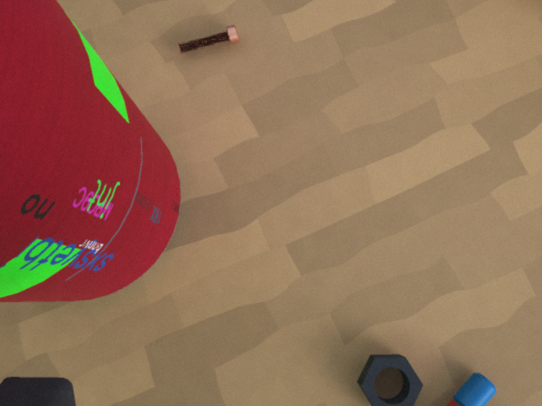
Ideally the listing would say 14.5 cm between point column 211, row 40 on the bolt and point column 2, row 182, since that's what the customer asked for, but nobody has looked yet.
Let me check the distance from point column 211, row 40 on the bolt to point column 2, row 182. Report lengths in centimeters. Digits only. 12
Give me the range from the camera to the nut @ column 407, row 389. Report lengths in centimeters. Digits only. 14.7
